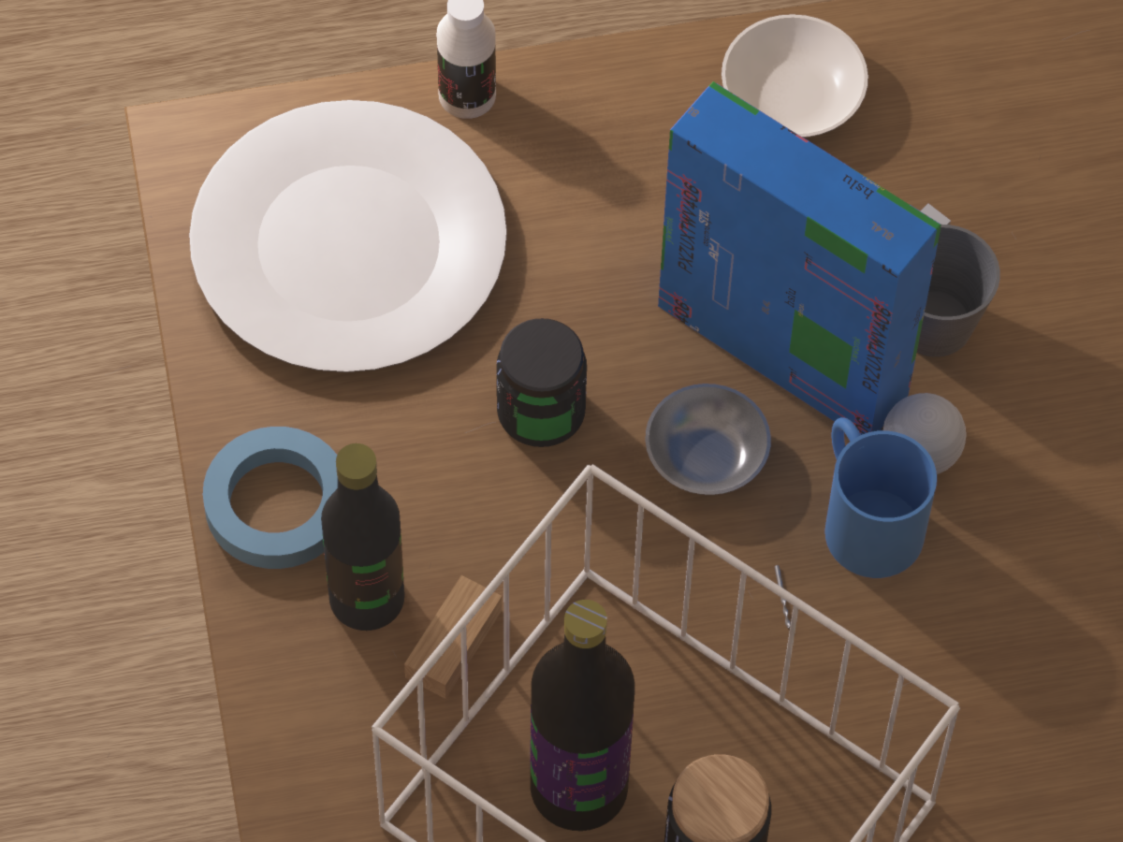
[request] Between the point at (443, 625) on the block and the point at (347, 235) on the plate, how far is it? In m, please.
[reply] about 0.38 meters
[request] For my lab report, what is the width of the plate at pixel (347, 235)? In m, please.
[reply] about 0.26 meters
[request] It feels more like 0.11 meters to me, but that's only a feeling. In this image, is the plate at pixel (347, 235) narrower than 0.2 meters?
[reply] no
